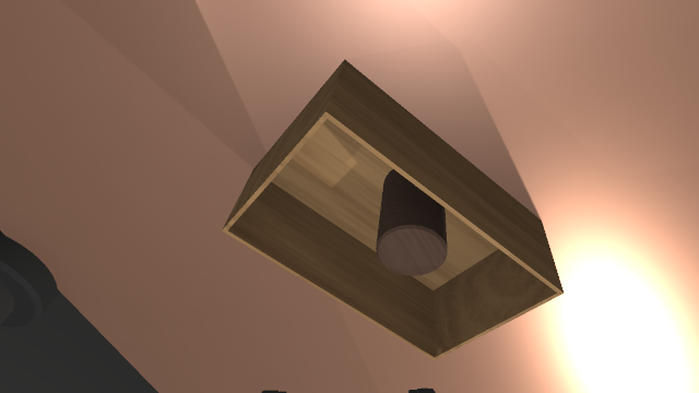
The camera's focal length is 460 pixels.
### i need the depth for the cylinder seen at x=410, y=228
About 193 mm.

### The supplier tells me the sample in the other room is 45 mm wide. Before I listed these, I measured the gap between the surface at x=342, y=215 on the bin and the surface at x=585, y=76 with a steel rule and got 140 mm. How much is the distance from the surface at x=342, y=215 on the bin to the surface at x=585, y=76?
140 mm.

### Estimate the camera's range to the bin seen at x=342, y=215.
About 263 mm.

